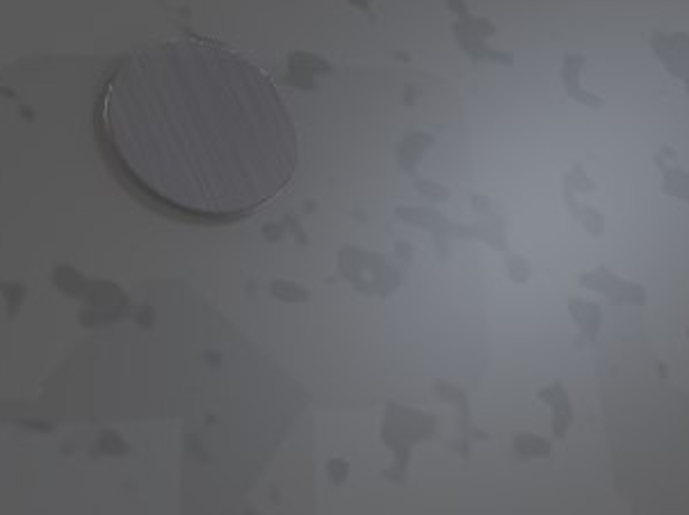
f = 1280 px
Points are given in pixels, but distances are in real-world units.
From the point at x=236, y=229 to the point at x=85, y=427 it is 3.3 cm.
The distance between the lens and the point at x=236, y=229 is 15.9 cm.
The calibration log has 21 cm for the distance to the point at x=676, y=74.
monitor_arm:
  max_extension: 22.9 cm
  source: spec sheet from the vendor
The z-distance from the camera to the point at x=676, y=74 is 21 cm.
